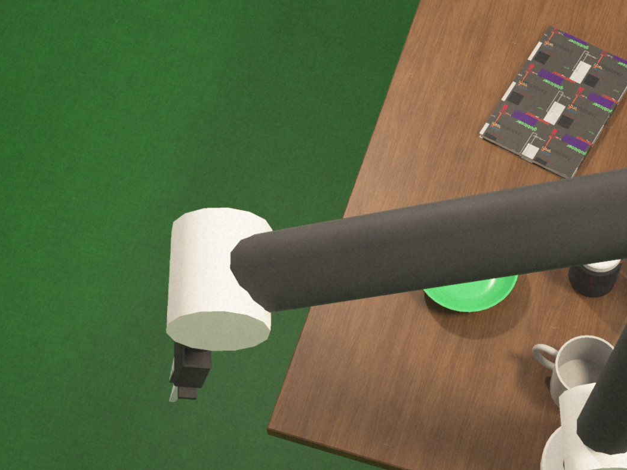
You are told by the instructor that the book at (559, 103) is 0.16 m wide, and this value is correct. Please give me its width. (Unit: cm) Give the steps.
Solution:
Actual size ≈ 16.0 cm (as stated)
There's nothing to calculate: the width is 16.0 cm.
